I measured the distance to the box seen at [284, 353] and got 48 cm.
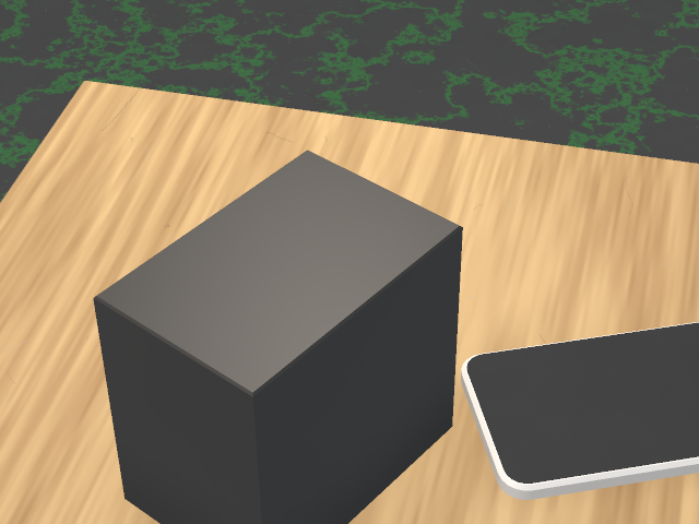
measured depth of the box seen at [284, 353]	48 cm.
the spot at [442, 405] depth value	57.9 cm.
